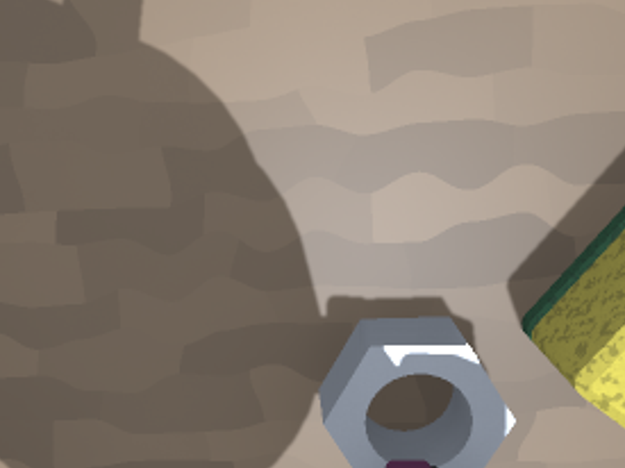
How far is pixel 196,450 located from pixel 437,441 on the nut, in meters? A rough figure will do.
0.05 m
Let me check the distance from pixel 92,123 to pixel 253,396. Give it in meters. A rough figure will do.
0.07 m
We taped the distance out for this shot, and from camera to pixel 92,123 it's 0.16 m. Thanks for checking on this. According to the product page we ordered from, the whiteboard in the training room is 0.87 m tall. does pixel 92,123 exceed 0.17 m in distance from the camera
no
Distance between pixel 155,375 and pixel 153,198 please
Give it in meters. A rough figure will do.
0.04 m
